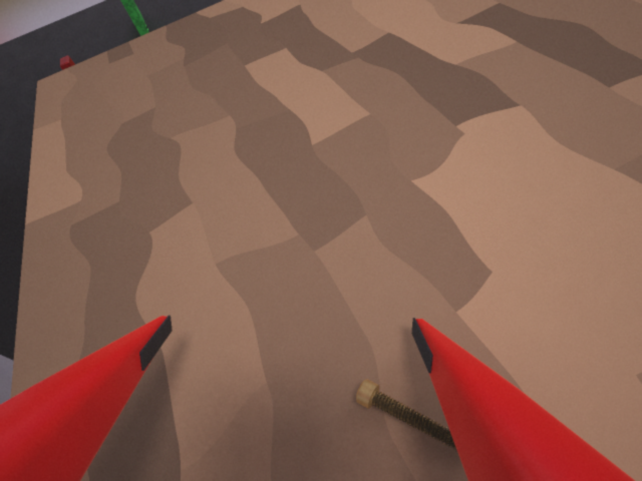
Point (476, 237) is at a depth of 18 cm.
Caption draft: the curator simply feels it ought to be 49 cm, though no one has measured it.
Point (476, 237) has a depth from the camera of 18 cm.
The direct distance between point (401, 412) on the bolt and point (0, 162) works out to 273 cm.
